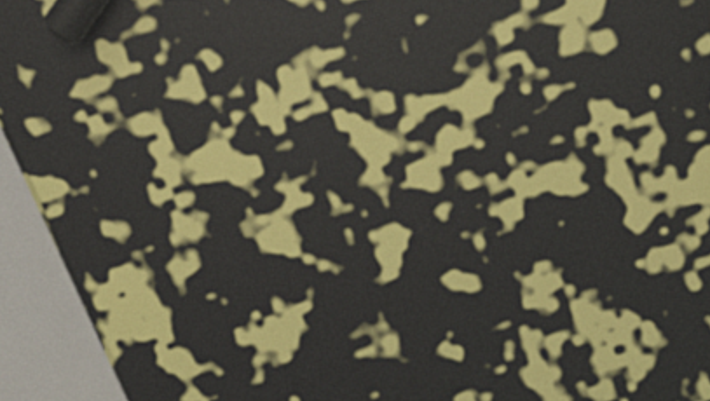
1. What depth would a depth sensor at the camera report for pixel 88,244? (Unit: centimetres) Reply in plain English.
In camera coordinates, pixel 88,244 has a depth of 21.8 centimetres.
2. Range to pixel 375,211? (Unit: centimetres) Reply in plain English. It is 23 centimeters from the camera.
The range from the camera to pixel 375,211 is 23 centimetres.
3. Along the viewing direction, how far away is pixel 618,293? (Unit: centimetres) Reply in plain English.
The distance from the camera to pixel 618,293 is 23.3 centimetres.
